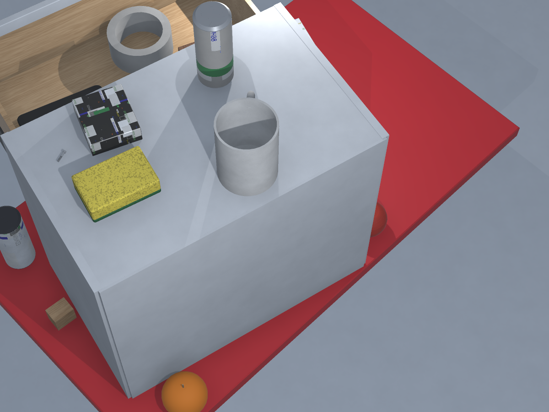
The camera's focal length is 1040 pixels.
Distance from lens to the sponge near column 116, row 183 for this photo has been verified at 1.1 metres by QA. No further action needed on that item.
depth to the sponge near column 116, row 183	1.1 metres
